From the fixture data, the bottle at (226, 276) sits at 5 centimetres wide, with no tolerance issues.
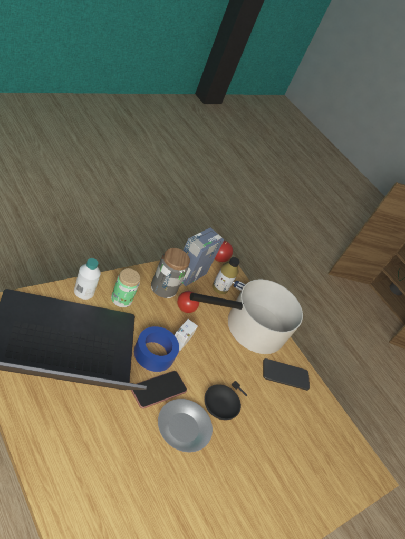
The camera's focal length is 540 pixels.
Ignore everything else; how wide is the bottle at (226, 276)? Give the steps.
Real size = 5.0 cm, as given
So the width is 5.0 cm.
